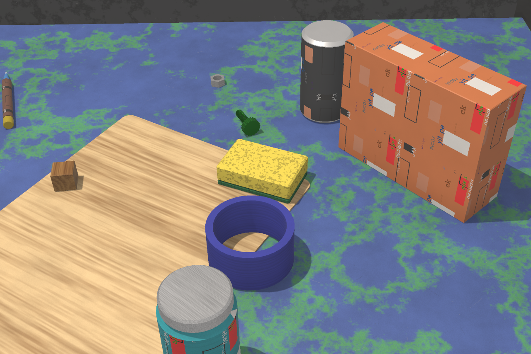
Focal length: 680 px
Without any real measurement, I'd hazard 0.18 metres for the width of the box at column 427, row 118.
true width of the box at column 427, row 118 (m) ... 0.21
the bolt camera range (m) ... 0.89
